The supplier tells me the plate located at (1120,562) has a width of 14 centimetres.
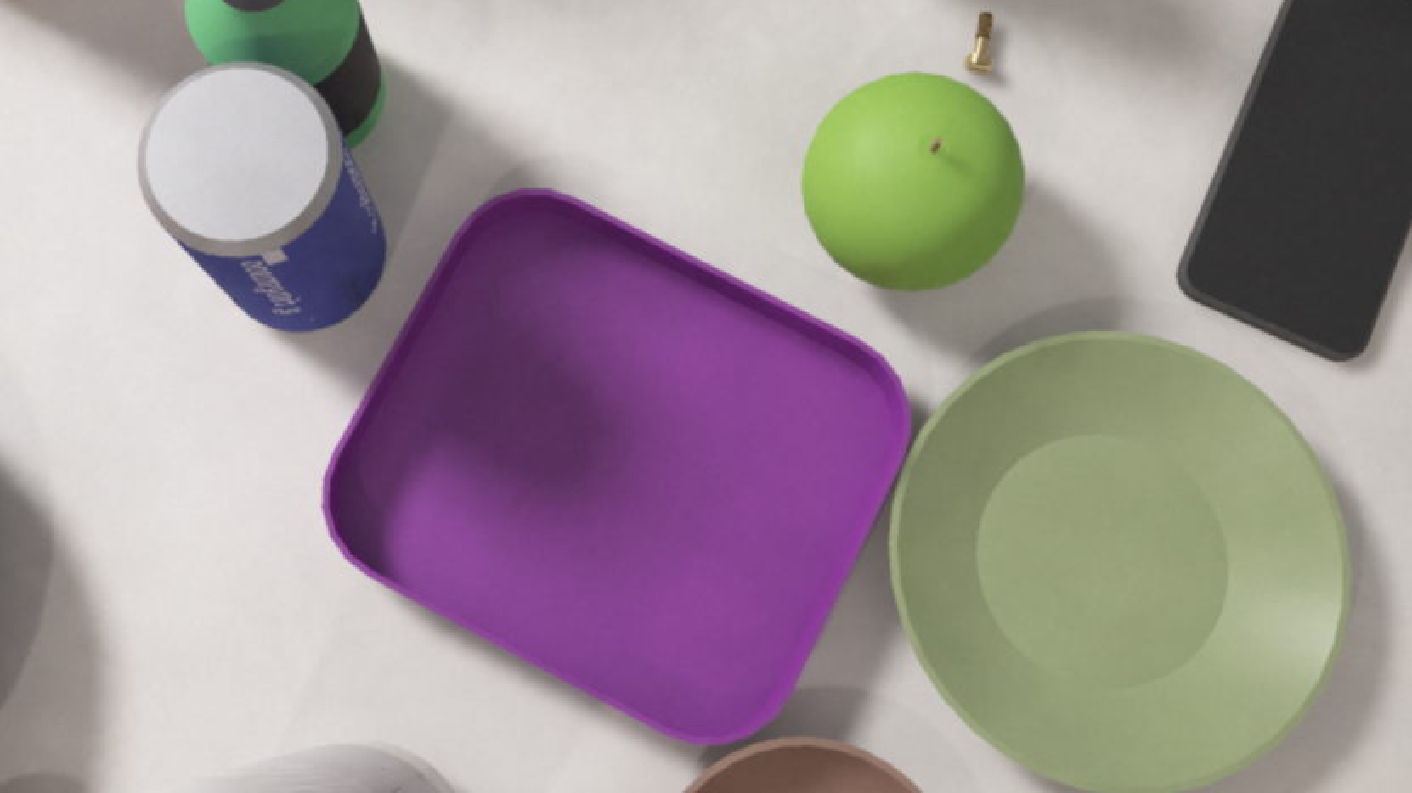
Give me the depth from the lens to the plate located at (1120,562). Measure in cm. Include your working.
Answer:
True size = 14.0 cm, as given
Edges: (951, 395), (1288, 732)
Size in pixels = √((1288 − 951)² + (732 − 395)²) = 477 px
Focal length ≈ 1570 px
Depth = focal length × true size ÷ size in pixels = 1570 × 14.0 ÷ 477 = 46.1 cm
